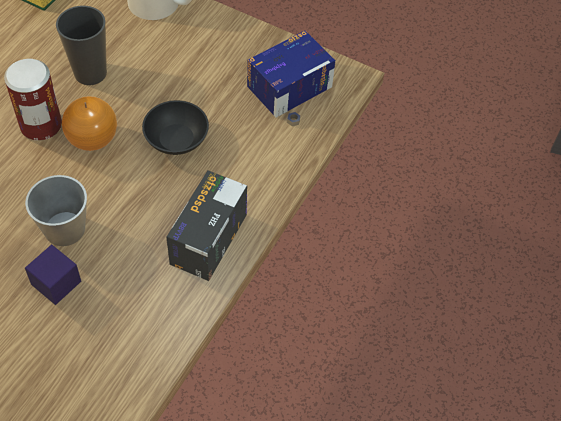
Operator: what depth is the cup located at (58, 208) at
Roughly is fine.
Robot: 1.3m
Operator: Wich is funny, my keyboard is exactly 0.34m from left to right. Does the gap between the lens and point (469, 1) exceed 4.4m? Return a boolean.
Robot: false
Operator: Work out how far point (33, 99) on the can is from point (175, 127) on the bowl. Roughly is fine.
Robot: 0.2m
